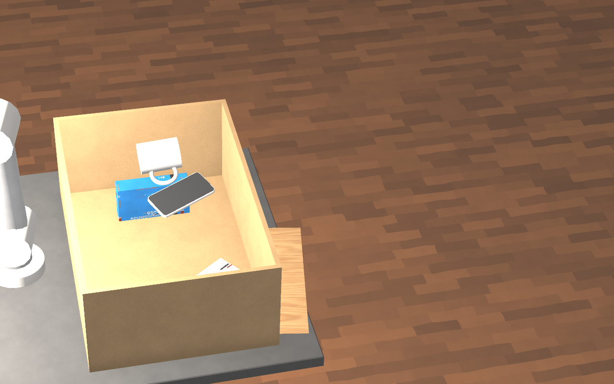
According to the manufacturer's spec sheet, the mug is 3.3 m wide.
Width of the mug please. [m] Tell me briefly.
Roughly 0.1 m. The 3.3 m figure must have the wrong number or unit.
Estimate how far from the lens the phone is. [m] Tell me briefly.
Maybe 3.14 m.
